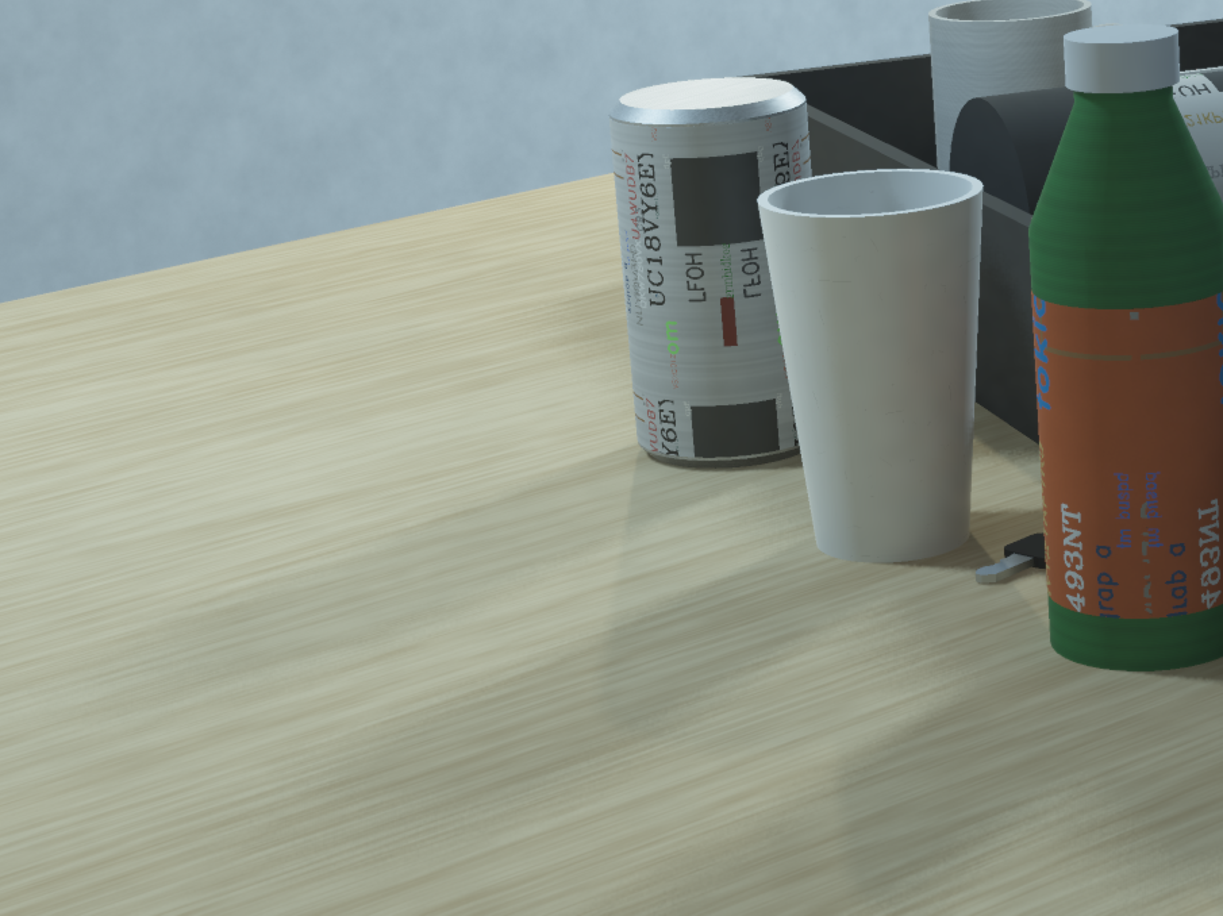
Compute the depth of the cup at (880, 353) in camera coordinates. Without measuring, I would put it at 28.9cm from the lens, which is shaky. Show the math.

Actual span ≈ 5.6 cm
Edge pixels: (785, 366), (975, 366)
Span in the image = 975 − 785 = 190 px
Focal length ≈ 3140 px
Distance from the camera = focal length × actual span / span in the image = 3140 × 5.6 / 190 = 92.5 cm
